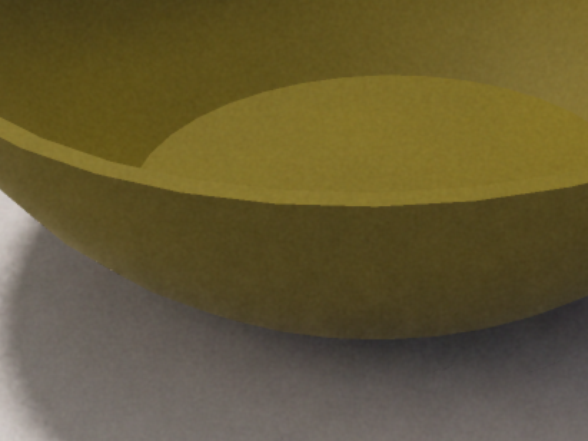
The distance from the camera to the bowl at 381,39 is 17.7 in.
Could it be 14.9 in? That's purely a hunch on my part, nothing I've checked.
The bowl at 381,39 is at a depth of 17.7 in.
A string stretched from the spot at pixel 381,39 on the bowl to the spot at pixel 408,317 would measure 3.3 in.
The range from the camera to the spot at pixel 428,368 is 15.4 in.
